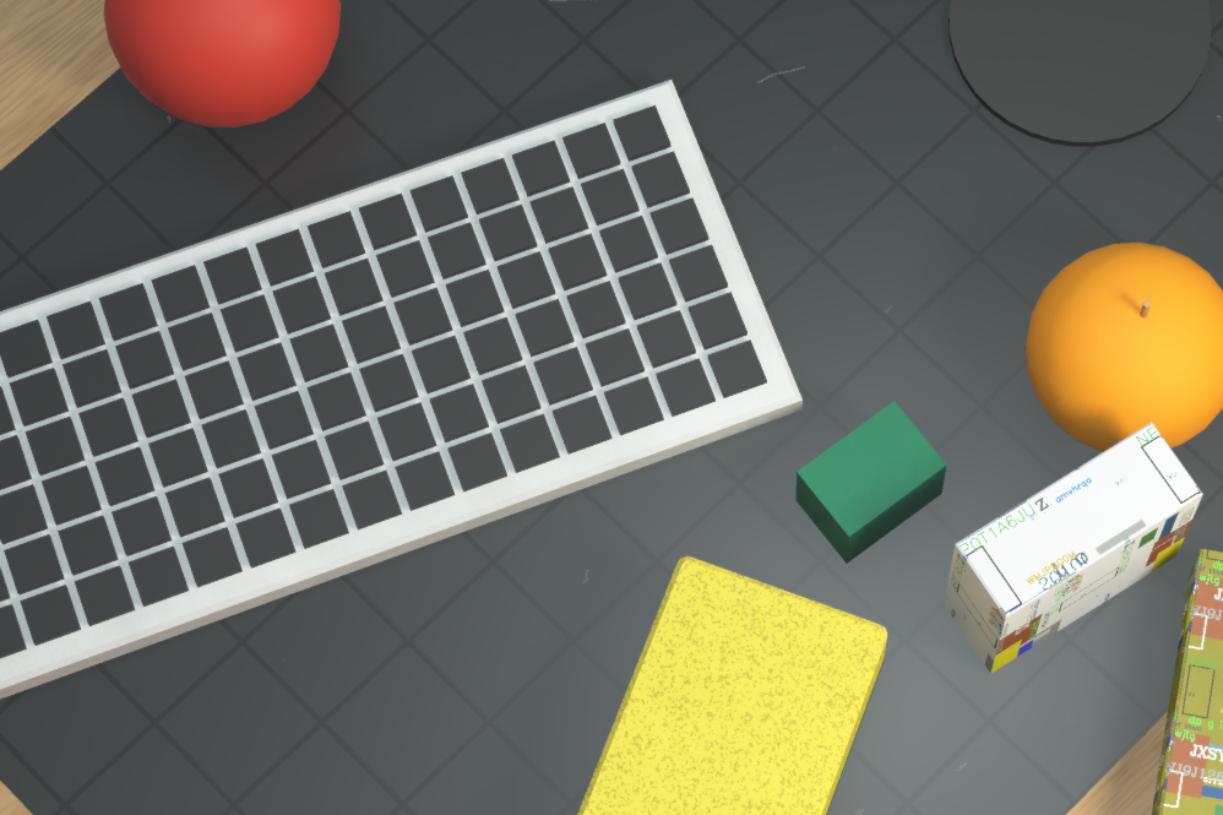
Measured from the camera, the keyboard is 112 centimeters away.
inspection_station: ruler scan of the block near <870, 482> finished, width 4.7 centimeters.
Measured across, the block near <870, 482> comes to 4.7 centimeters.
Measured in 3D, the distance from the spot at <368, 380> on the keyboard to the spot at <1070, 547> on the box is 25.5 centimeters.
